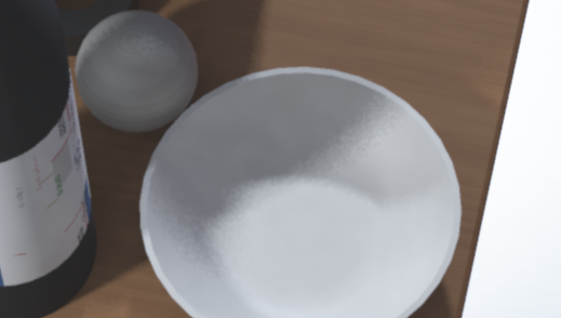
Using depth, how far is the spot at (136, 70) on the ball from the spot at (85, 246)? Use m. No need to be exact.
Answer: 0.08
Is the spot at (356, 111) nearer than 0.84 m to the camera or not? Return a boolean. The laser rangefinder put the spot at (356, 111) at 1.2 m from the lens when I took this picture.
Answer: false
